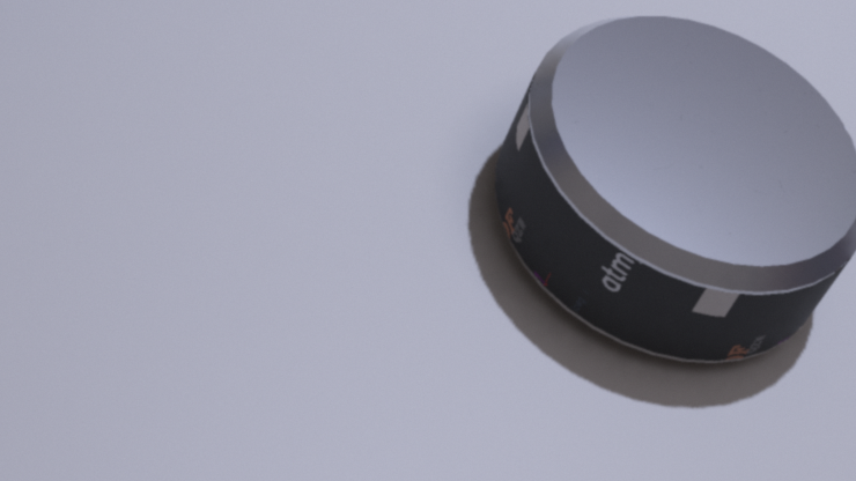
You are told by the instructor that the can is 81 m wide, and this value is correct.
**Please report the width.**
Roughly 81 millimetres. The 81 m figure must have the wrong number or unit.

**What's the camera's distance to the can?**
Approximately 382 millimetres.

